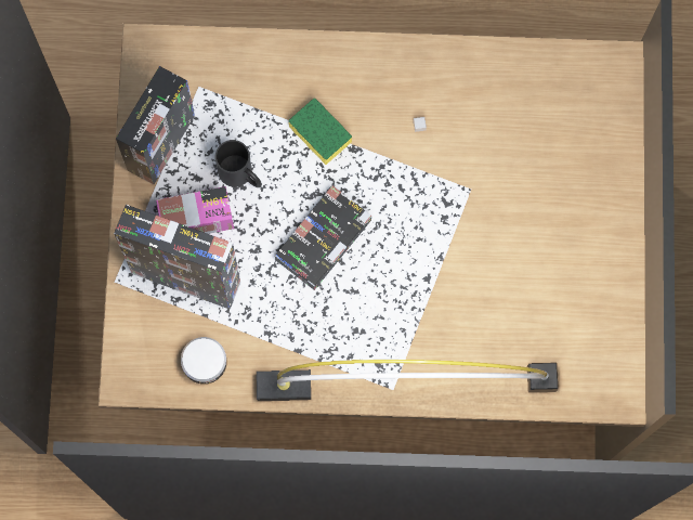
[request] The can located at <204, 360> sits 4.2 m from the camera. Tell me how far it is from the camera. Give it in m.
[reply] 4.2 m
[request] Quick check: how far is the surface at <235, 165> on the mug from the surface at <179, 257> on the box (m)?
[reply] 0.5 m
